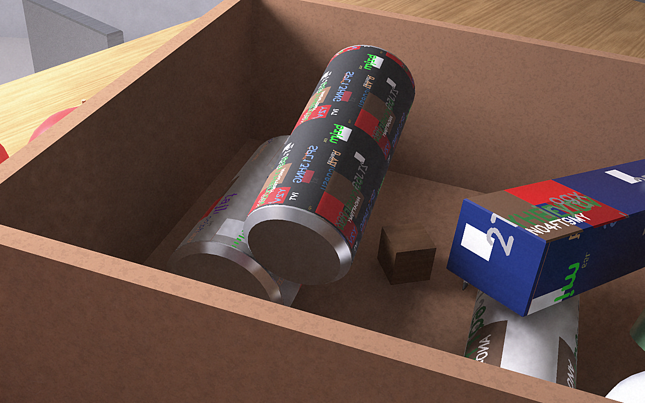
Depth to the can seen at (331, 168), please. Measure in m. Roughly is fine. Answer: 0.33
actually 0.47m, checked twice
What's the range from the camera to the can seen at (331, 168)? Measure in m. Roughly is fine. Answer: 0.47
